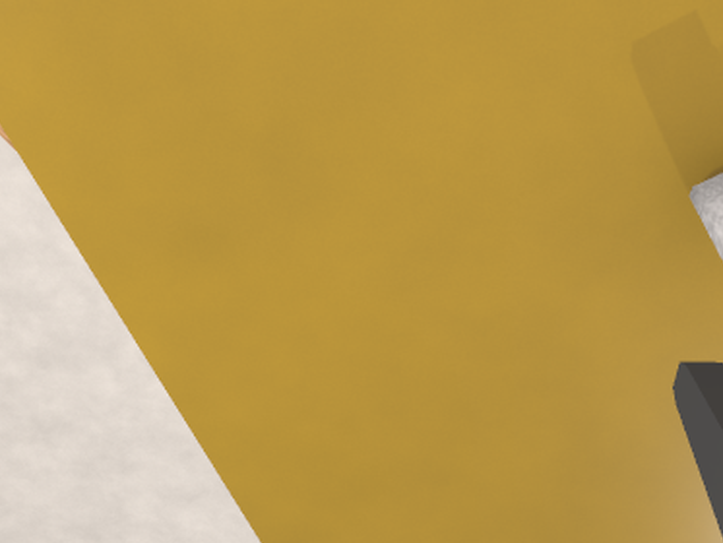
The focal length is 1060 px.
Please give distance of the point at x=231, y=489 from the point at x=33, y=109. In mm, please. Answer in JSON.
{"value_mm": 139}

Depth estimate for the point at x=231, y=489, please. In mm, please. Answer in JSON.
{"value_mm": 328}

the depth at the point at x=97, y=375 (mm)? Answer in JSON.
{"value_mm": 1490}

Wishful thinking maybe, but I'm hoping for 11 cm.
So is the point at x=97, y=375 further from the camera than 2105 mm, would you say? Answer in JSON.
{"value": false}

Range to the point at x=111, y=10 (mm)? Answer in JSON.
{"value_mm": 234}

